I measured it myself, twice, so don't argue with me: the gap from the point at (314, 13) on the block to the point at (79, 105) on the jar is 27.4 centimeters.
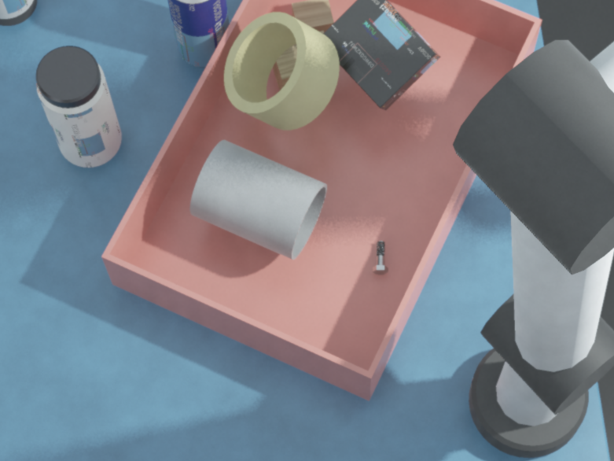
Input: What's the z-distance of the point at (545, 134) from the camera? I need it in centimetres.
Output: 74.9 centimeters
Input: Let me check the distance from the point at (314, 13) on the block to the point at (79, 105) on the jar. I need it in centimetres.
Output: 27.4 centimeters
